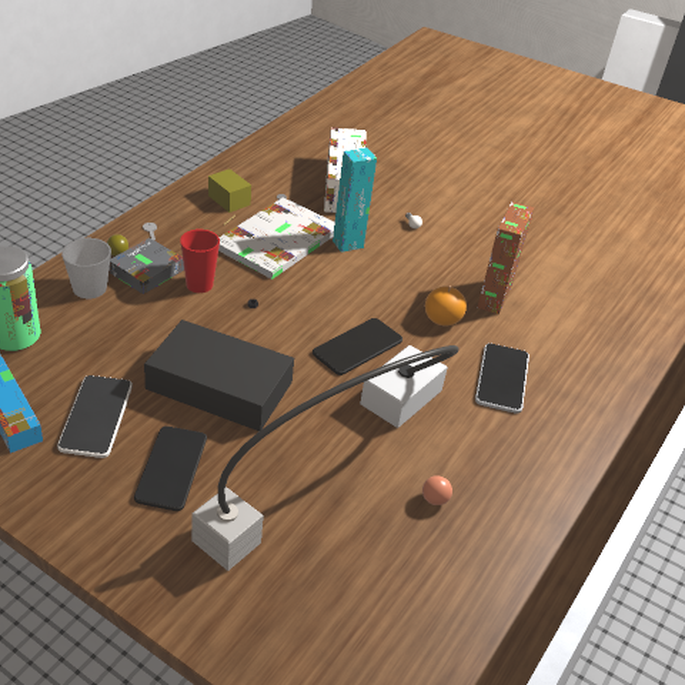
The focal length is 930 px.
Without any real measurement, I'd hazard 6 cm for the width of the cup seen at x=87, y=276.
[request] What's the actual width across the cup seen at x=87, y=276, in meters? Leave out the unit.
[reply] 0.07
